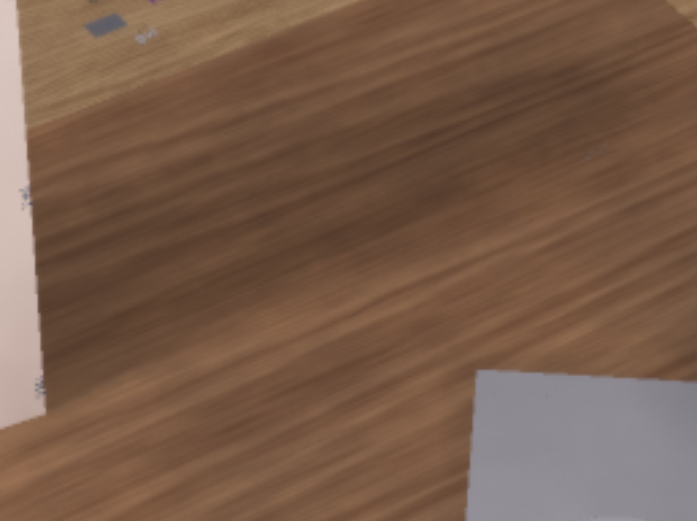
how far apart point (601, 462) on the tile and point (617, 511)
2.4 centimeters

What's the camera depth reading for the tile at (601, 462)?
120.6 centimeters

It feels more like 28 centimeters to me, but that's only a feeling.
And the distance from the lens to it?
120.6 centimeters

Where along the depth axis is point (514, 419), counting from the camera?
122.2 centimeters

